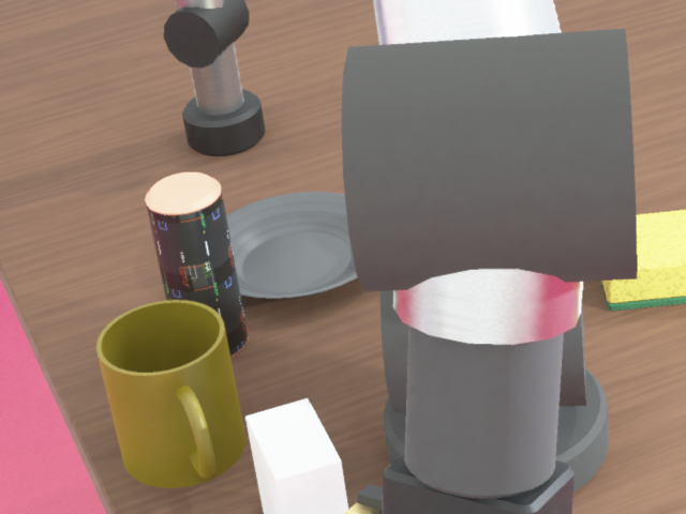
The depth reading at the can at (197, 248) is 1213 millimeters.
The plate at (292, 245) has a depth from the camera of 1384 millimeters.
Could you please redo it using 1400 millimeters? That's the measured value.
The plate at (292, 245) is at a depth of 1400 millimeters.
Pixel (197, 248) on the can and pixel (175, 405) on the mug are 138 millimeters apart.
